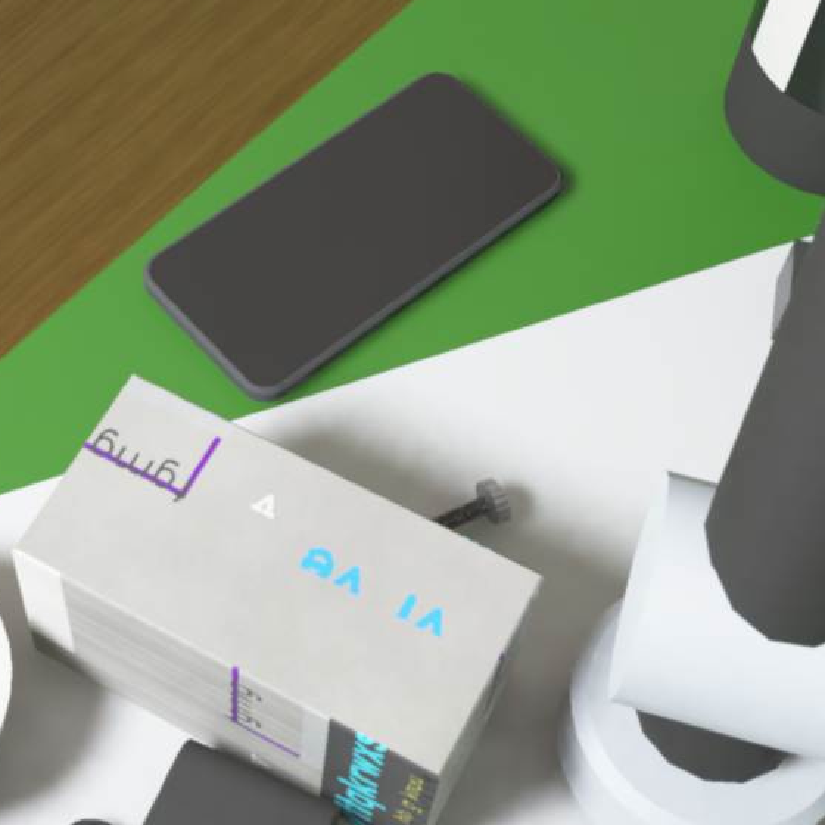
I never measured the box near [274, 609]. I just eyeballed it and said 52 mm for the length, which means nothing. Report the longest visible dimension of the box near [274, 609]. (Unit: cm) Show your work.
Distance ≈ 48.6 cm
Edge pixels: (48, 498), (484, 719)
Span in the image = √((484 − 48)² + (719 − 498)²) = 489 px
Focal length ≈ 1820 px
Actual span = distance × span in the image ÷ focal length = 48.6 × 489 ÷ 1820 = 13.1 cm
